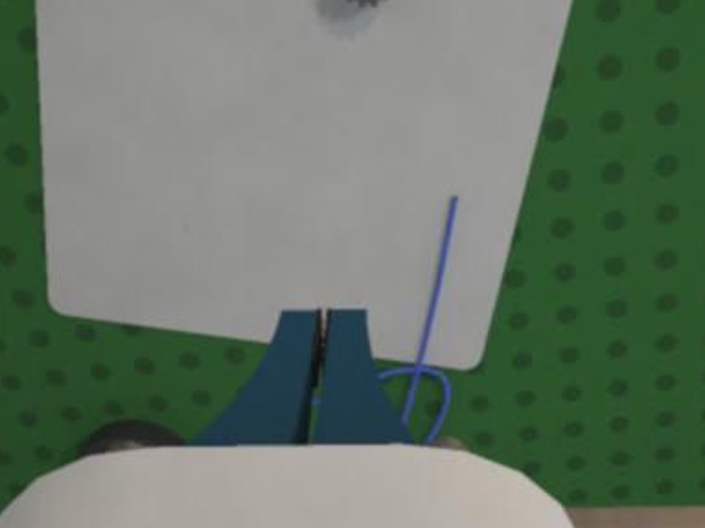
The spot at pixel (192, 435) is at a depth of 57 cm.
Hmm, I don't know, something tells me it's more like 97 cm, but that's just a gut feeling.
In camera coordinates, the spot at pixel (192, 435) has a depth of 57 cm.
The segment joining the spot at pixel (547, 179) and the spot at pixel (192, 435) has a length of 32 cm.
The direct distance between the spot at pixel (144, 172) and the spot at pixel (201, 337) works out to 13 cm.
